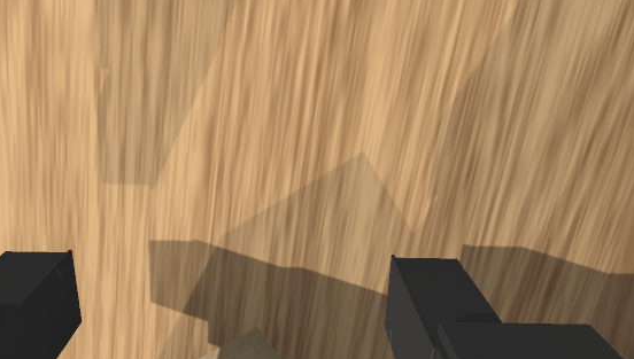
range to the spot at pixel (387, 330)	9.5 centimetres
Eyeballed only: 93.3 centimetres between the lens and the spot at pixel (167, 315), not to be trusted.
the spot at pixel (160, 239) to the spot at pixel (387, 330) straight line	5.6 centimetres
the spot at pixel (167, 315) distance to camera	11.5 centimetres
